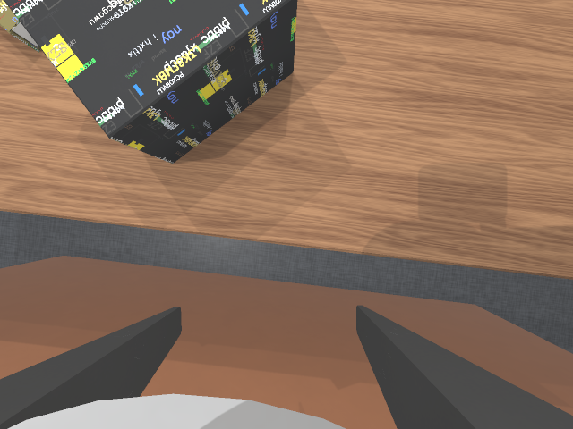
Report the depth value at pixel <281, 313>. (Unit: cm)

75.9 centimeters

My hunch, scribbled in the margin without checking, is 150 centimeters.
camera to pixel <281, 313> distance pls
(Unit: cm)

75.9 centimeters

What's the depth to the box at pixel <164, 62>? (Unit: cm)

11.9 centimeters

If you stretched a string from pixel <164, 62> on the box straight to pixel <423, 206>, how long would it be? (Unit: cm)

18.5 centimeters

